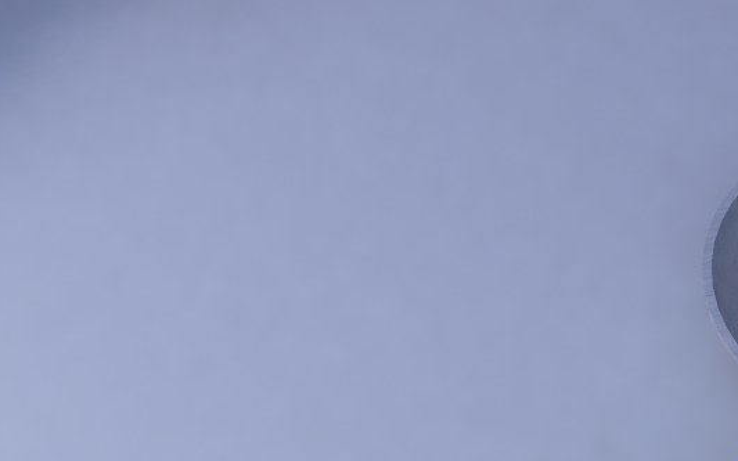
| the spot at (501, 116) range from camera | 1104 mm |
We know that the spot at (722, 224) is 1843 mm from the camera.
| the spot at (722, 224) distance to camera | 1843 mm |
